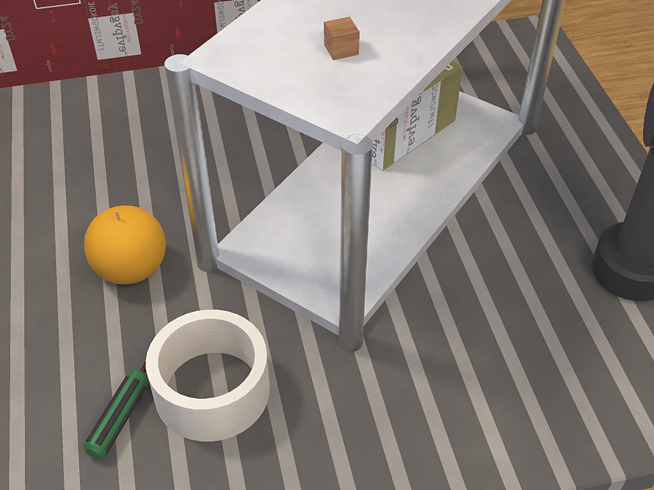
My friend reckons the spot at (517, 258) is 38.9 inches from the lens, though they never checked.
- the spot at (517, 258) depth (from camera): 33.1 inches
